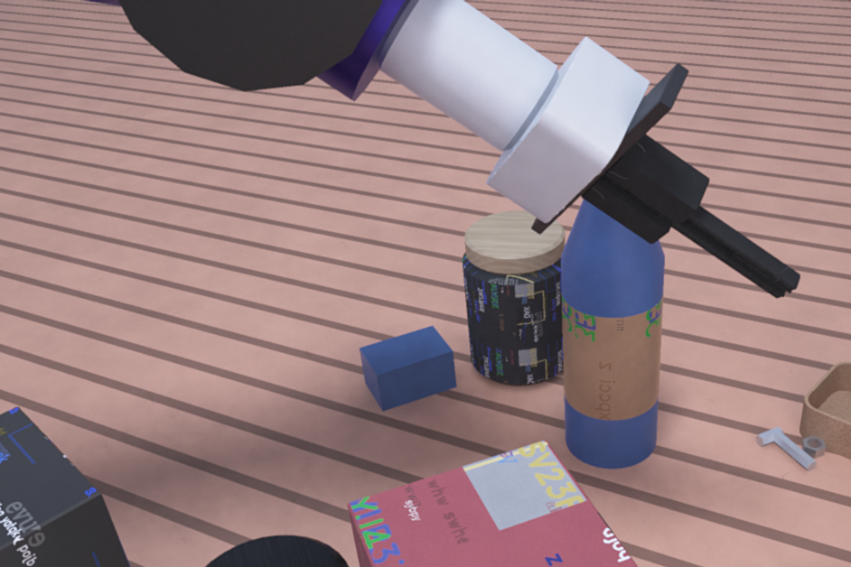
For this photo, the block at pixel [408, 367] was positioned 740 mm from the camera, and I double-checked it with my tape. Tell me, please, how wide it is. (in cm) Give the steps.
Distance ≈ 74.0 cm (your figure)
Endpoints: (365, 381), (452, 354)
Apparent size = √((452 - 365)² + (381 - 354)²) = 91 px
Focal length ≈ 930 px
True size = distance × apparent size / focal length = 74.0 × 91 / 930 = 7.2 cm
